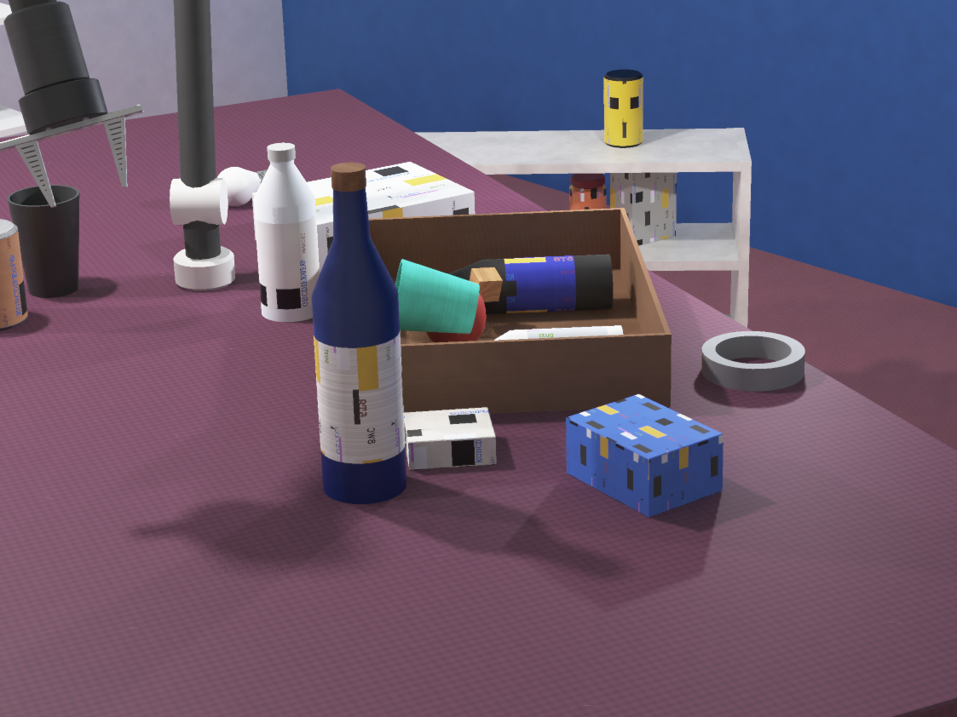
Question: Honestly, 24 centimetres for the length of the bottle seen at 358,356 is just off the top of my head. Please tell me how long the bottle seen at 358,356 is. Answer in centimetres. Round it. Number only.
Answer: 31

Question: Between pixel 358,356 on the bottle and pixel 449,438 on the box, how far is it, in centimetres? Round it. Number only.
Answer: 15

